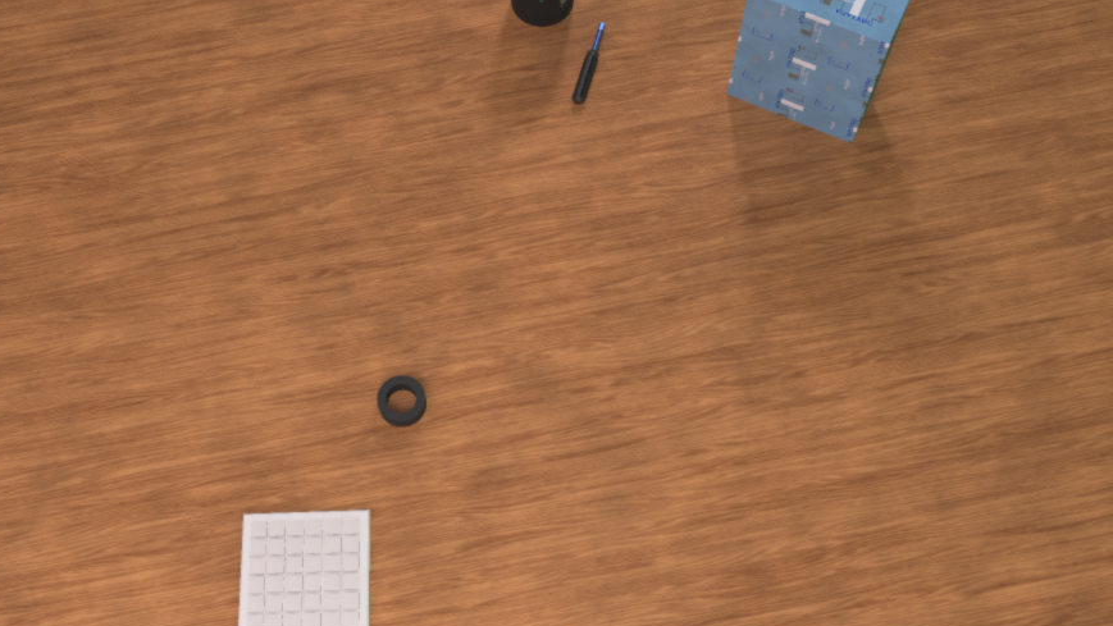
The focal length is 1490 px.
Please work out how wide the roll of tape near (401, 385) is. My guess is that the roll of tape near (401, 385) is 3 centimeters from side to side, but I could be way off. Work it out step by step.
Distance from the camera ≈ 157.1 cm
Endpoints: (378, 407), (424, 395)
Span in pixels = √((424 - 378)² + (407 - 395)²) = 48 px
Real span = distance from the camera · span in pixels / focal length = 157.1 · 48 / 1490 = 5.1 cm
